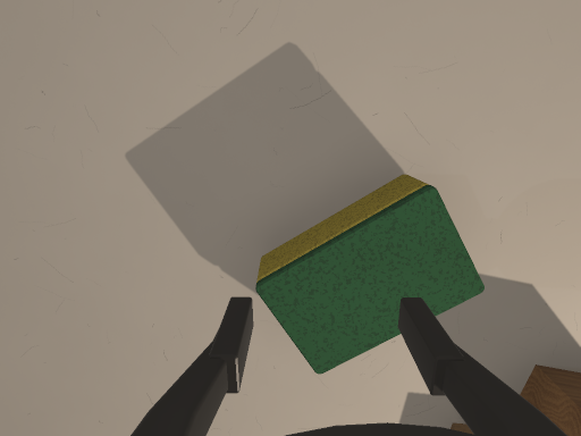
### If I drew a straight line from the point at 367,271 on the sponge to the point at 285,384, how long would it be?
0.126 m

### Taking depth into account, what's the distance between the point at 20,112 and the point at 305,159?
0.163 m

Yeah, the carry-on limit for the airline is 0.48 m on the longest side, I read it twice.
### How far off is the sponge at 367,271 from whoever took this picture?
0.17 m

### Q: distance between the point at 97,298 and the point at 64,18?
0.165 m

